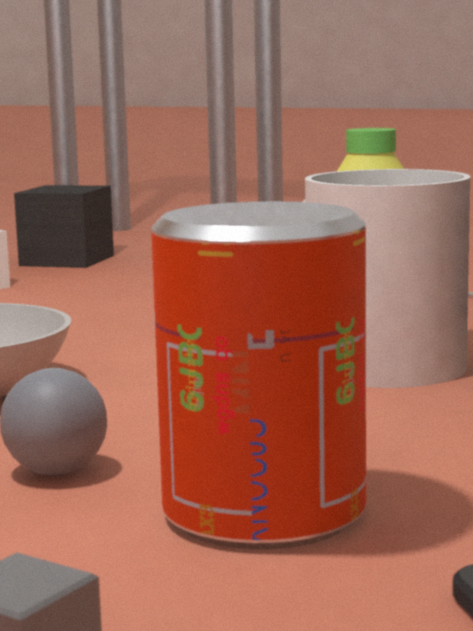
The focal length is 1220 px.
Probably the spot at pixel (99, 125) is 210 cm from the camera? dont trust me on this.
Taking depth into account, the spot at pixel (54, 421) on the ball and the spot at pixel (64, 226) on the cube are 51.5 cm apart.
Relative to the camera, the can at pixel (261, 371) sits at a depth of 39.7 cm.
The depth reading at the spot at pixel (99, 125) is 295.5 cm.
